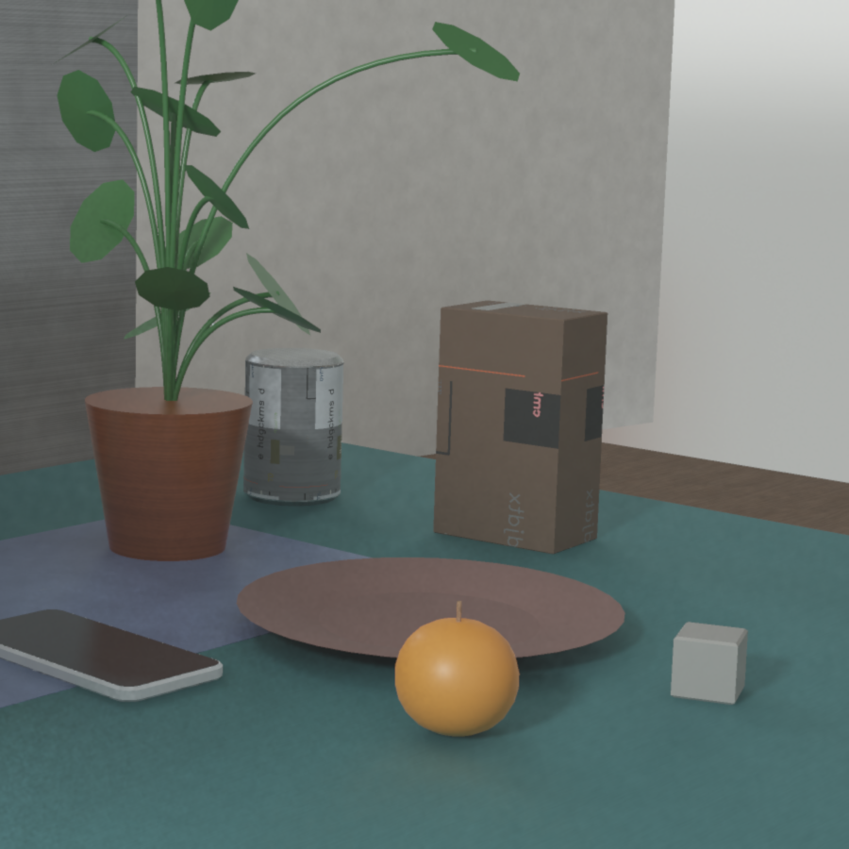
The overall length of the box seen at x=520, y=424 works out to 0.167 m.
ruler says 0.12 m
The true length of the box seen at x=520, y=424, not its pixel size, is 0.12 m.
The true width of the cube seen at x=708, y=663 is 0.027 m.
